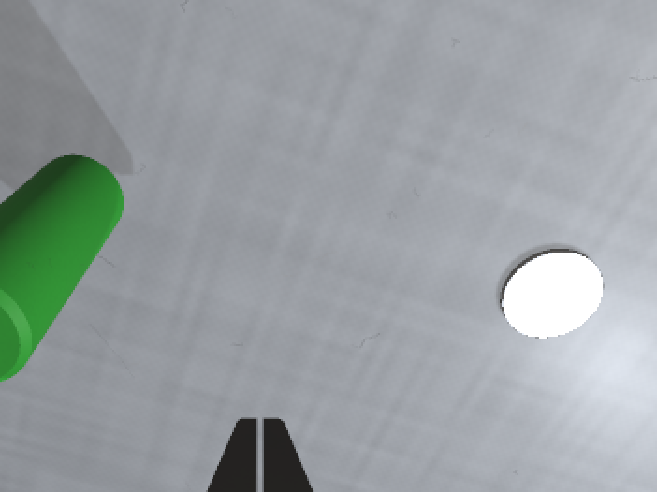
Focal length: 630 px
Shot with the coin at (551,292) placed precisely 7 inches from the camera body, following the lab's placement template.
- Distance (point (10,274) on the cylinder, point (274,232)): 3 inches
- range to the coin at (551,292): 7 inches
